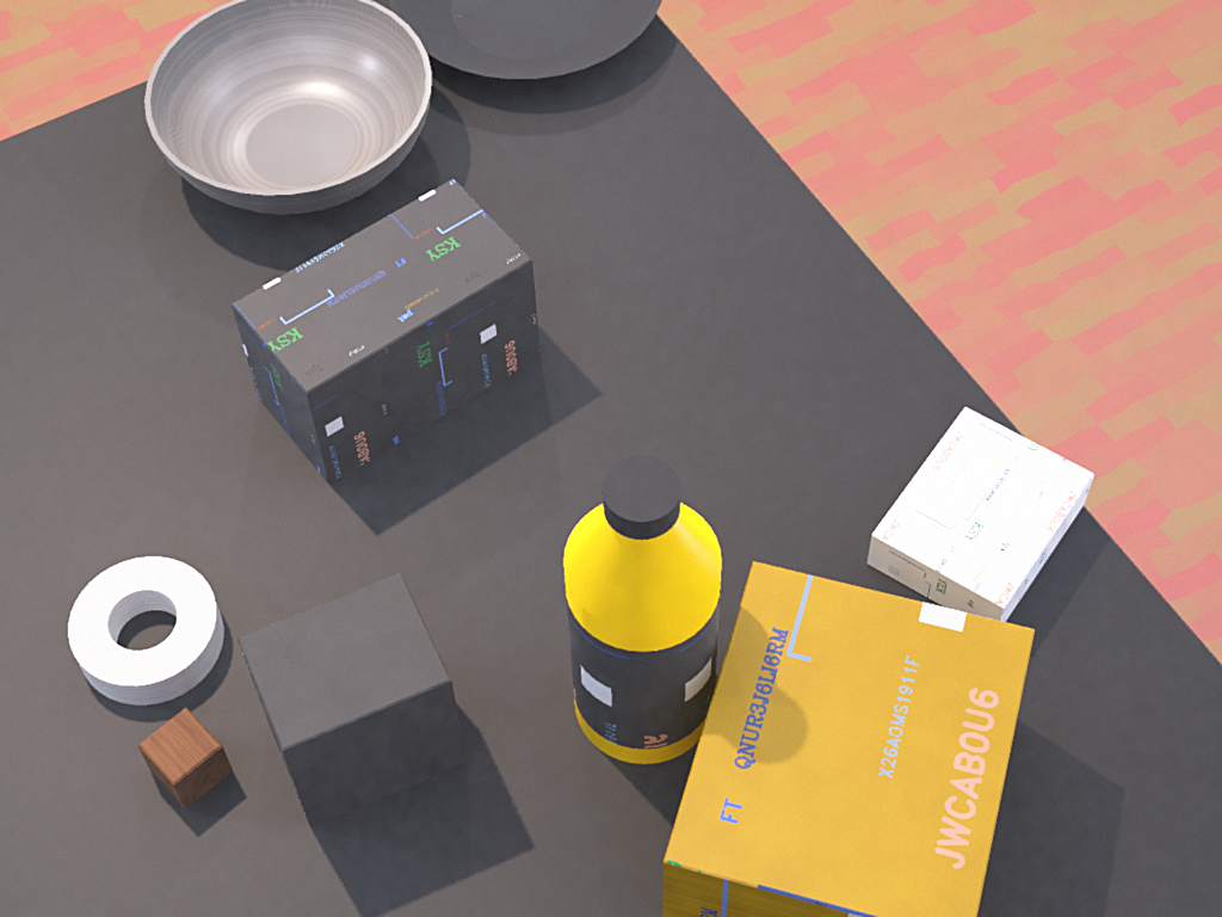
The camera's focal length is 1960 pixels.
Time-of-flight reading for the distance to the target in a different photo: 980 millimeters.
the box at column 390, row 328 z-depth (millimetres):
915
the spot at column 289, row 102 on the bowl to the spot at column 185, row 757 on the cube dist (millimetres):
412
